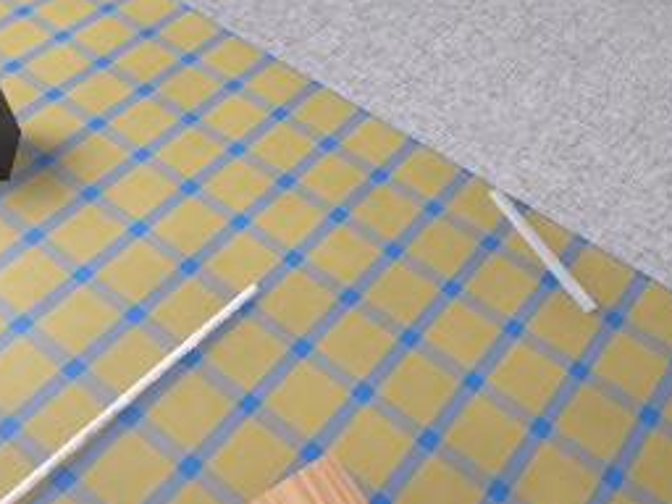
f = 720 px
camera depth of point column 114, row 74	40.5 centimetres
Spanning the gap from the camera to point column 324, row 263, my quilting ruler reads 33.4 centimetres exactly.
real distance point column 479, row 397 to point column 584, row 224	125.3 centimetres
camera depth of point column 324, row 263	33.4 centimetres
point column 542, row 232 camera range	34.7 centimetres
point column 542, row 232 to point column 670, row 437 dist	11.1 centimetres
